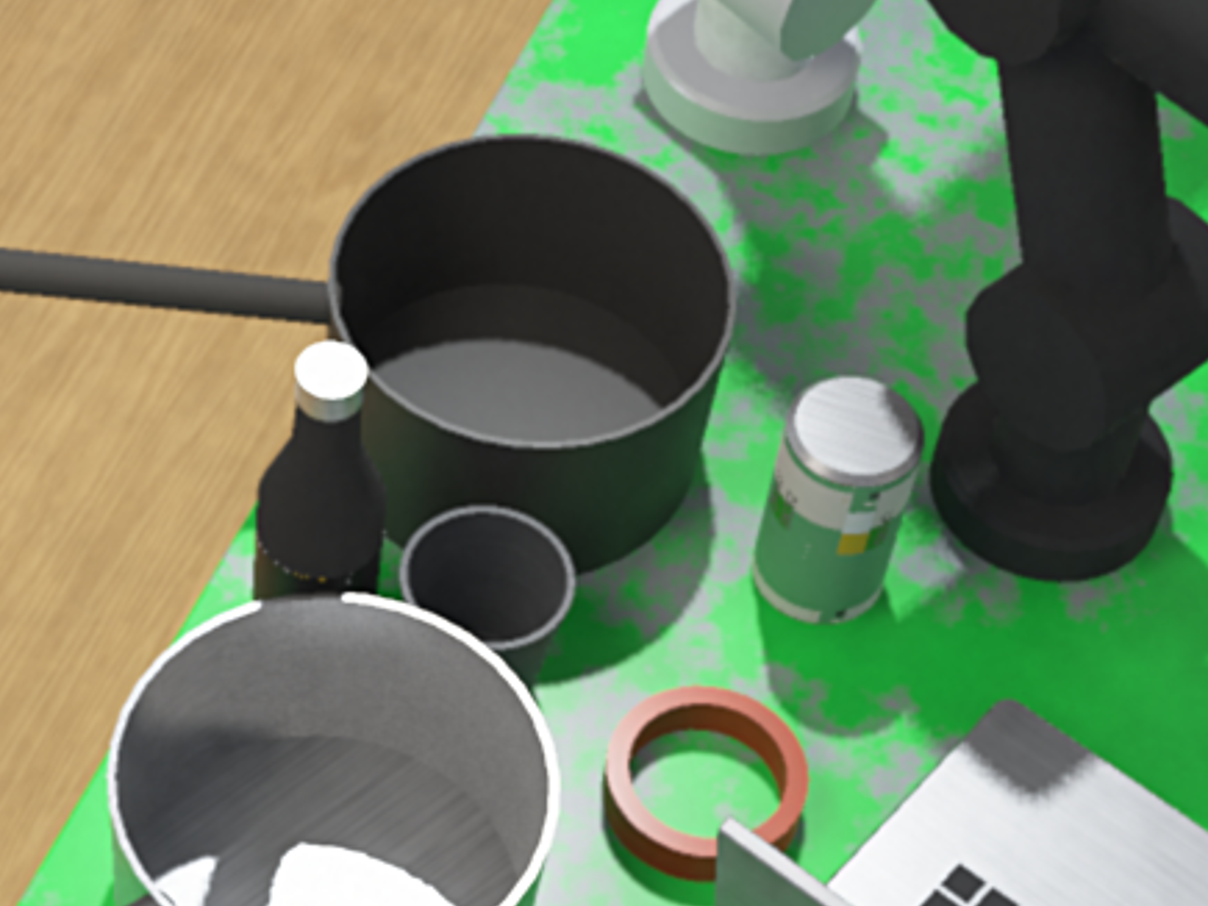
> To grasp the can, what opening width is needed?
0.06 m.
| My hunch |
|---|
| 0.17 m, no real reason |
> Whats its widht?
0.06 m.
